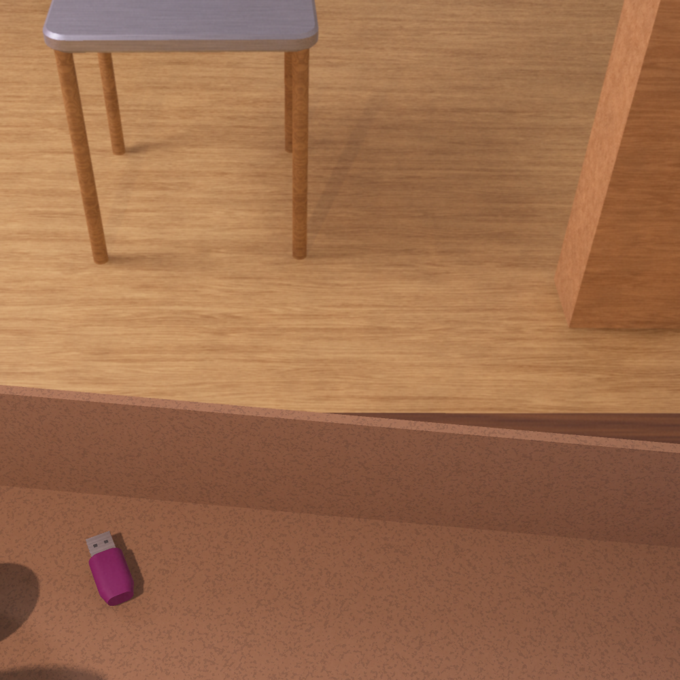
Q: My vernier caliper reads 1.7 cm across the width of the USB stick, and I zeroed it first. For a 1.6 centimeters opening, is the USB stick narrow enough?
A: nope
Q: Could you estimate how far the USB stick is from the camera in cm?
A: 46.5 centimeters
